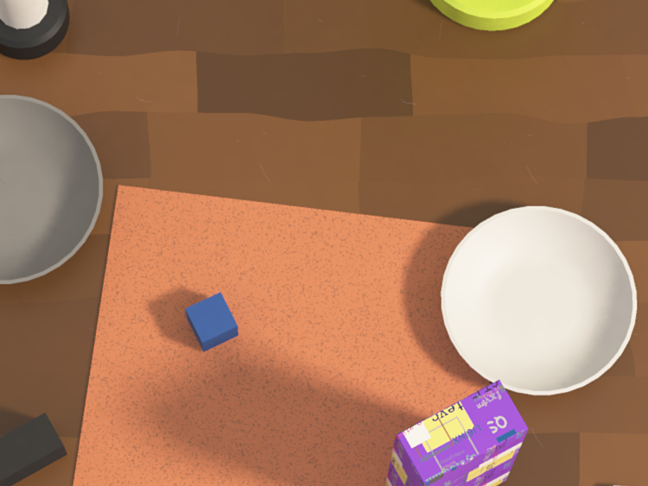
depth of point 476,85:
2.07 m
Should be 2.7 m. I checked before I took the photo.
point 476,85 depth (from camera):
2.7 m
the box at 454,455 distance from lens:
2.34 m
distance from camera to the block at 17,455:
2.54 m
